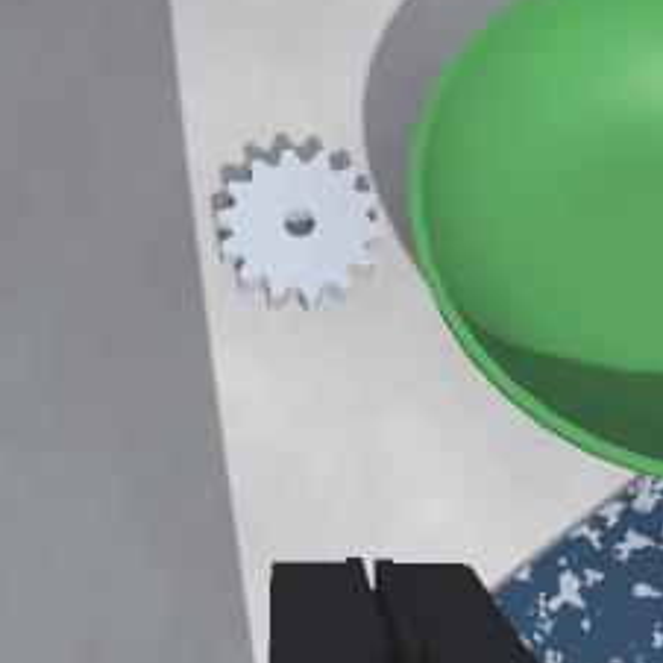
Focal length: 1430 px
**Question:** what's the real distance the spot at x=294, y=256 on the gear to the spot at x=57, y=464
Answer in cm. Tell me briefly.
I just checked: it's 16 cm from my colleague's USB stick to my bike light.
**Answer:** Roughly 8.1 cm.

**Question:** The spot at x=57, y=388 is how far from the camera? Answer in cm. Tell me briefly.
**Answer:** About 37 cm from the camera.

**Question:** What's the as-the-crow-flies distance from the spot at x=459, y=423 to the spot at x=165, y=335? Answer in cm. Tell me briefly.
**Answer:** About 7.8 cm, straight-line.

